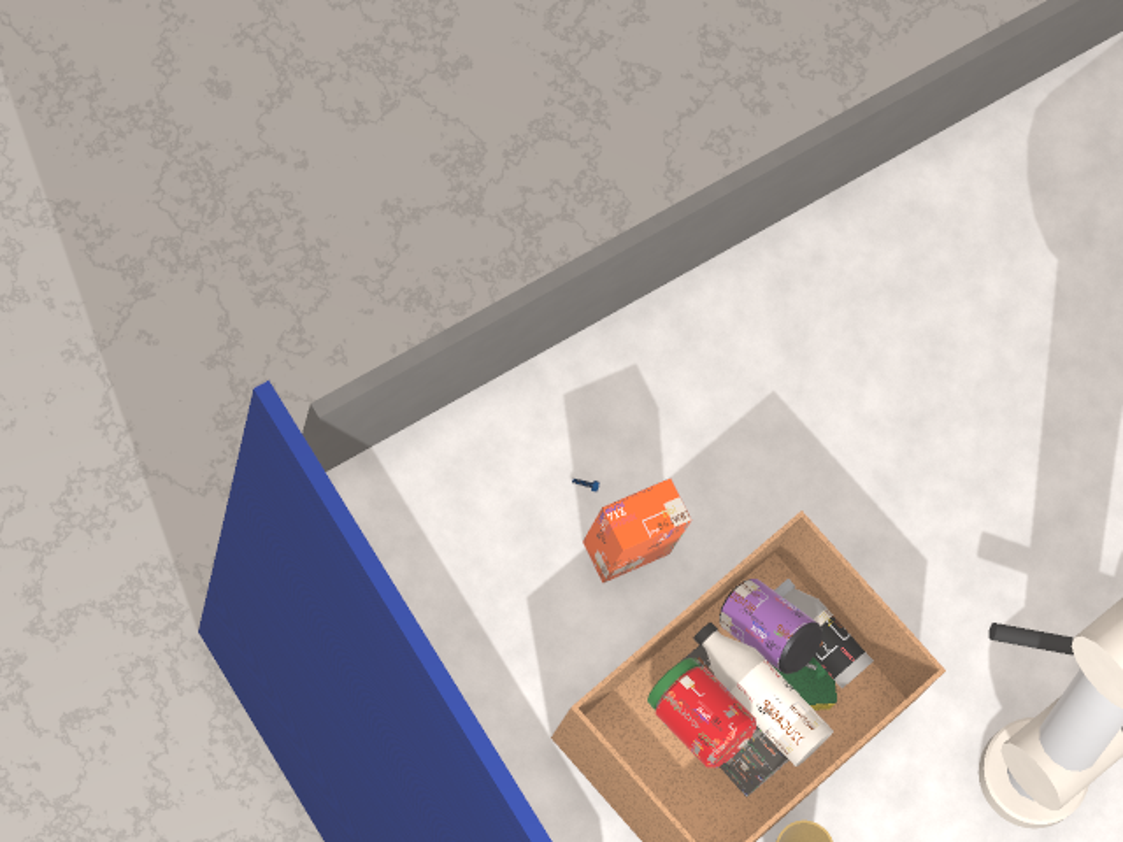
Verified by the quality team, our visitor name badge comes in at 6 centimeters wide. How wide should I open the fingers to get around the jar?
8 centimeters
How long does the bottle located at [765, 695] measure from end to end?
20 centimeters
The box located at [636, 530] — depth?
468 centimeters
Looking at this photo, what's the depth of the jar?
458 centimeters
